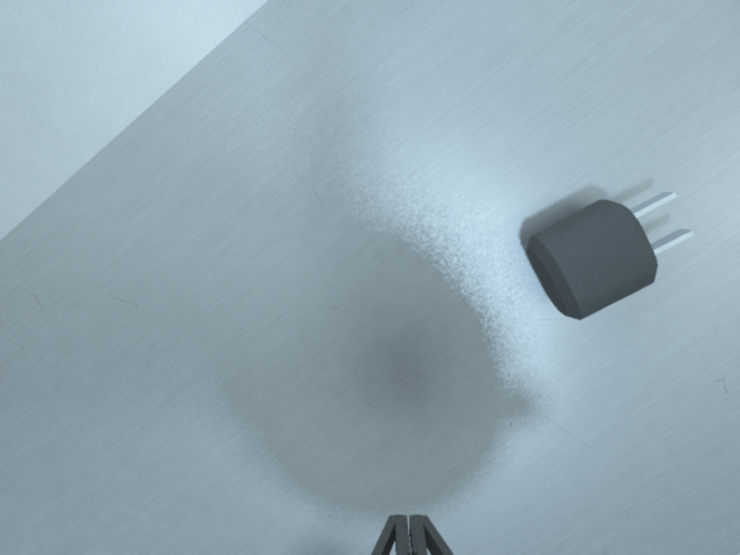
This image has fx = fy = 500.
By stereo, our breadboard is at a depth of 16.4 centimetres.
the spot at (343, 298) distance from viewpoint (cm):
16.9
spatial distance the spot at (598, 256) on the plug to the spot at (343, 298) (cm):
8
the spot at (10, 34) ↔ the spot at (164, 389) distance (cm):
12.6
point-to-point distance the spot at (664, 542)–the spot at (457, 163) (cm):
15.7
